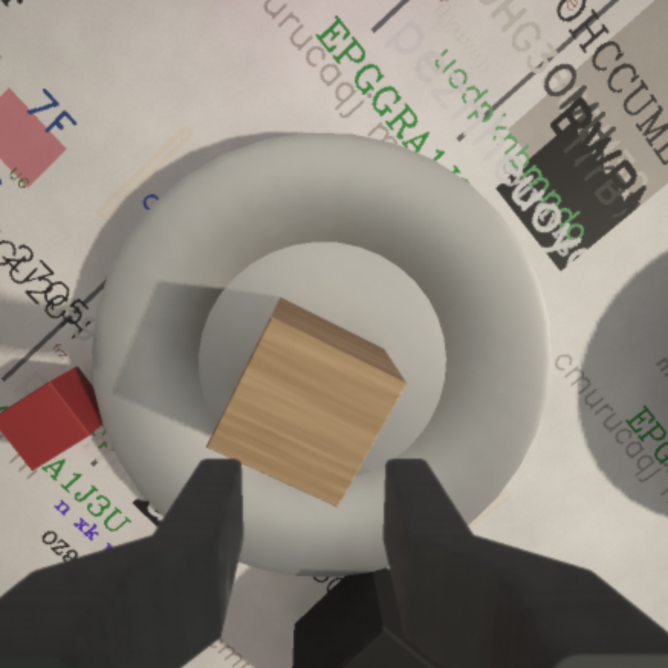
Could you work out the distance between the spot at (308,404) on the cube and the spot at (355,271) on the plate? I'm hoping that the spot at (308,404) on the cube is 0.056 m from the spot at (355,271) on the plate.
0.067 m

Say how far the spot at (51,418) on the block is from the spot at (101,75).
0.136 m

